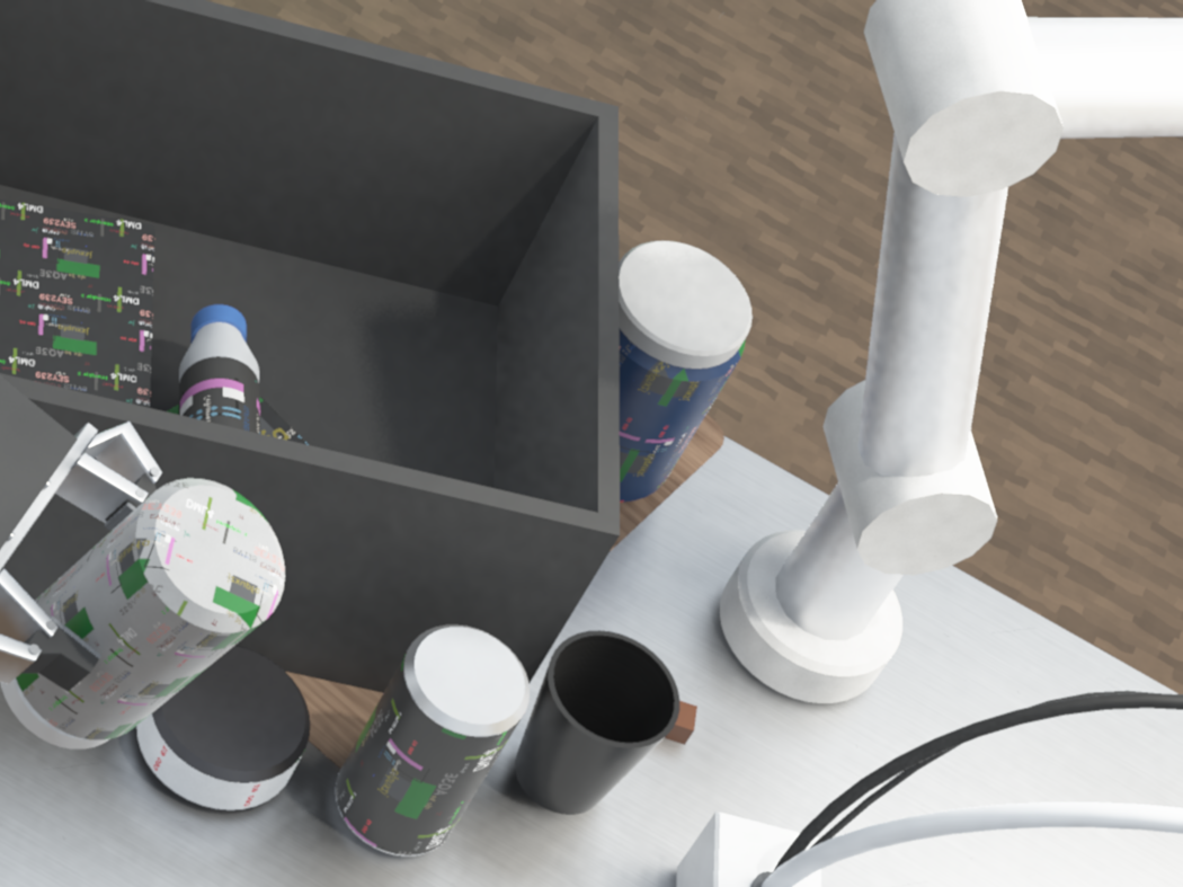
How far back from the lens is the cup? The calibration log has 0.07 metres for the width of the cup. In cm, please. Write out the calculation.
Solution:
Real size = 7.0 cm (given)
Edges: (544, 677), (633, 766)
Size in pixels = sqrt((633 - 544)^2 + (766 - 677)^2) = 126 px
Focal length ≈ 4050 px
Depth = focal length * real size / size in pixels = 4050 * 7.0 / 126 = 225.0 cm
